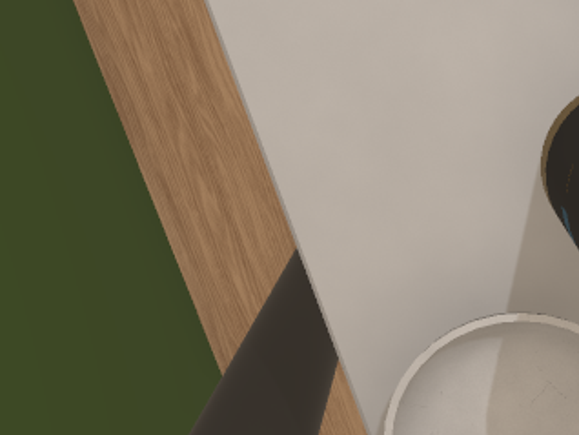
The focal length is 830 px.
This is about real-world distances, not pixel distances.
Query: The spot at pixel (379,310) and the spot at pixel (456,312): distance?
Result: about 3.1 cm
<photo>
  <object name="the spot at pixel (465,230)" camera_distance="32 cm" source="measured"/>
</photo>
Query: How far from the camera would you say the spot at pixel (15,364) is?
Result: about 74.9 cm
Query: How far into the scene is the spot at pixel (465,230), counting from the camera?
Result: 32 cm
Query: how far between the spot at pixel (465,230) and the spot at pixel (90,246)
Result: about 67.2 cm
